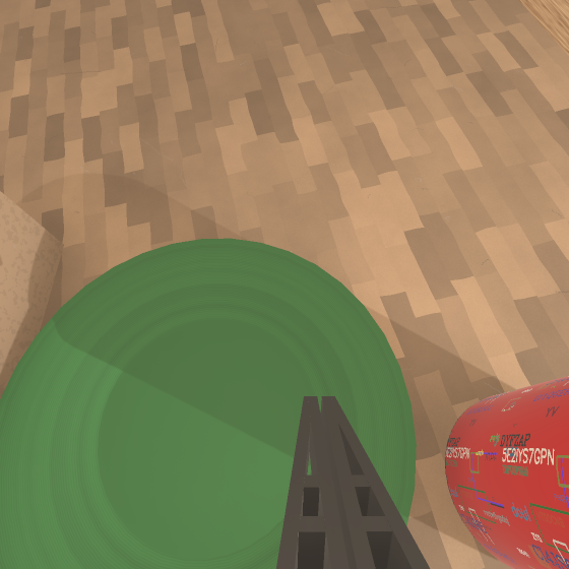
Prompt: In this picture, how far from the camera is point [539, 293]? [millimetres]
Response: 205 millimetres

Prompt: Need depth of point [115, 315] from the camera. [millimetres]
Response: 197 millimetres

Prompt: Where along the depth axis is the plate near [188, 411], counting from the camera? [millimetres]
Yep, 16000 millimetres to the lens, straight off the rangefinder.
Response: I think there's been a mix-up: it looks like 184 millimetres, not 16000 millimetres.

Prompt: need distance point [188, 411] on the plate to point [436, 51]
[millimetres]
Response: 325 millimetres

